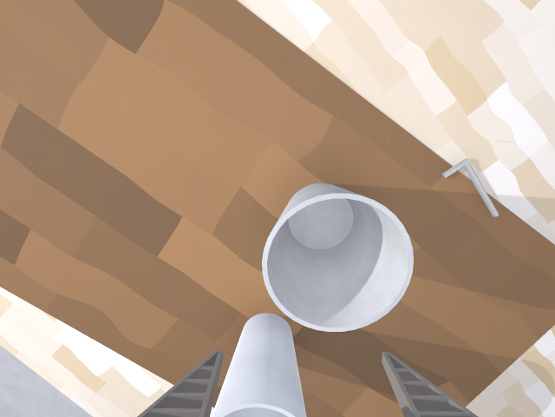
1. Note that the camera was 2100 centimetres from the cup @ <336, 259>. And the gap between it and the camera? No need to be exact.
2100 centimetres can't be right. It looks like about 27 centimetres.
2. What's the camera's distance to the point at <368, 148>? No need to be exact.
27 centimetres
